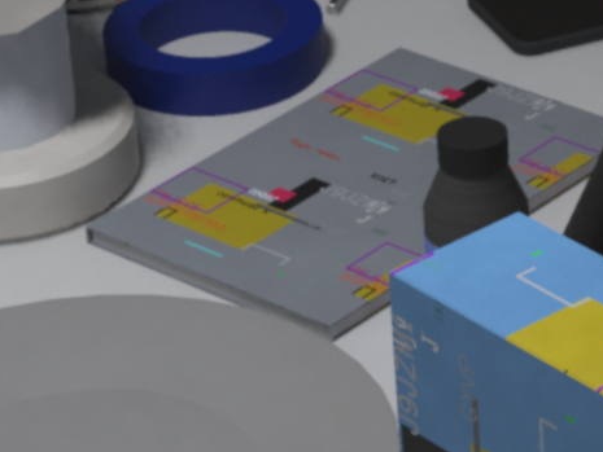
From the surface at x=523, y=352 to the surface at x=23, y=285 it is 51.7 centimeters.
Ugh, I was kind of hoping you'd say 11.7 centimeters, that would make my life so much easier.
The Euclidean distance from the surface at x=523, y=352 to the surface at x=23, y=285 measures 51.7 centimeters.
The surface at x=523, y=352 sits 111.3 centimeters from the camera.
